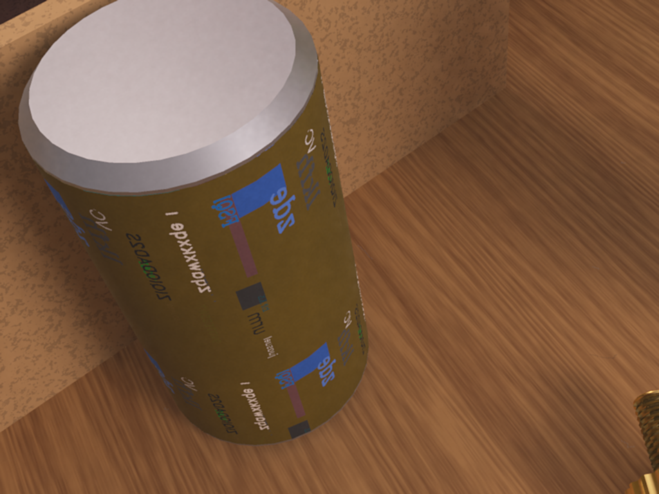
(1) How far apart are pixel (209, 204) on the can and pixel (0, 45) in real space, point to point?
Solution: ~70 mm
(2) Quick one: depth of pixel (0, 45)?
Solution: Estimated at 193 mm.
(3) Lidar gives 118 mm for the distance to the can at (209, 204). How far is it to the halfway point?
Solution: It works out to 59 mm.
